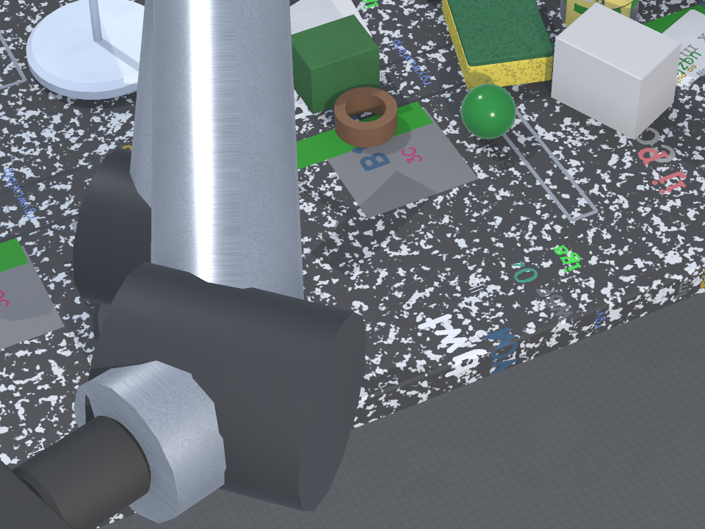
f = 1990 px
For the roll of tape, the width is 0.05 metres.
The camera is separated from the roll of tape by 1.54 metres.
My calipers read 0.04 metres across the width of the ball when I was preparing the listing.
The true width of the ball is 0.04 metres.
